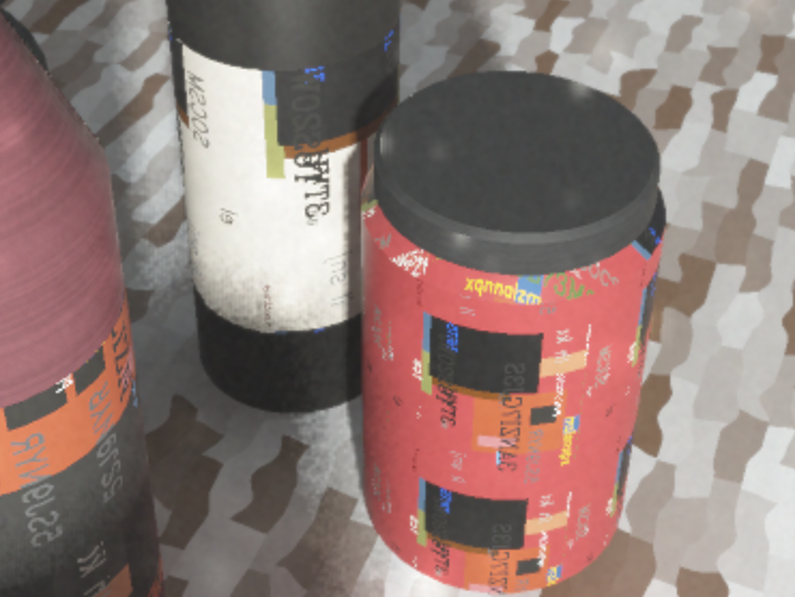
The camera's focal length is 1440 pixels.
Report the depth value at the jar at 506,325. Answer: approximately 39.1 centimeters
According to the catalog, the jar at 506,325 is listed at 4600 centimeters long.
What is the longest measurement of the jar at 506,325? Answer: It looks closer to 16.5 centimeters, so I'd double-check that 4600 centimeters.
